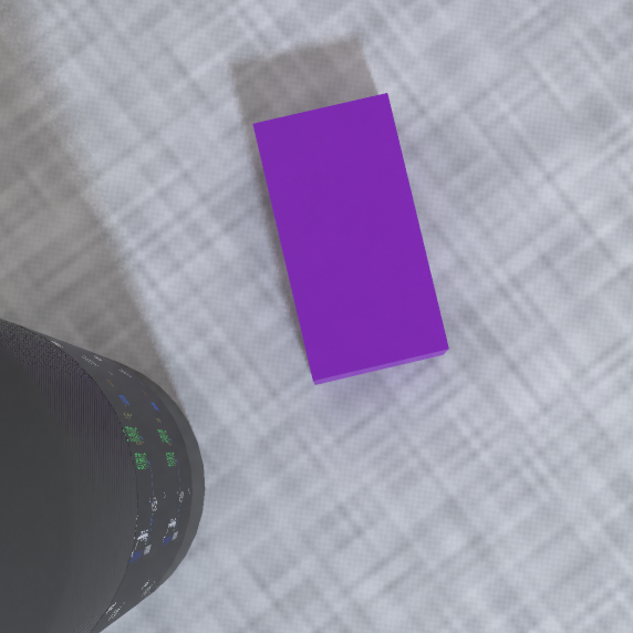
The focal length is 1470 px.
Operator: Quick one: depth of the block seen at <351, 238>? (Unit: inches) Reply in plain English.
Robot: Along the camera's viewing axis, the block seen at <351, 238> is 18.2 inches out.
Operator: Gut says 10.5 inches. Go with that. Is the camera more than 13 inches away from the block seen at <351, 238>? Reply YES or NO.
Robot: YES
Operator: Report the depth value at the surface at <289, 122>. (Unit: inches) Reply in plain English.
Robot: The z-distance from the camera to the surface at <289, 122> is 18.4 inches.
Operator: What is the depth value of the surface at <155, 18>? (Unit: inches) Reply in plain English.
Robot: Seen from the camera, the surface at <155, 18> lies at a depth of 19.8 inches.
